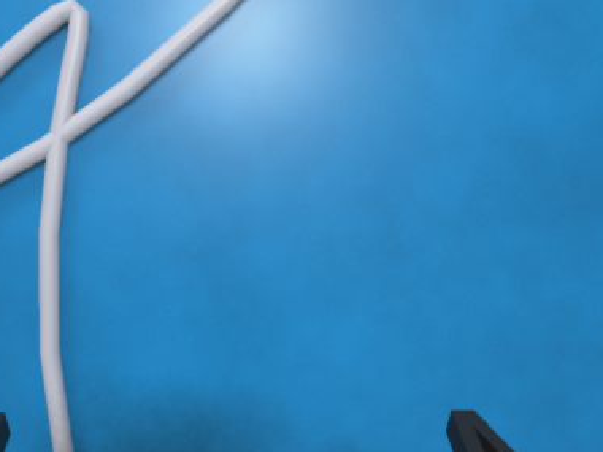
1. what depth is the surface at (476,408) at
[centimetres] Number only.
25.1
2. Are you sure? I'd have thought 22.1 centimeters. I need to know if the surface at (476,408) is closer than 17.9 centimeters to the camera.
No.
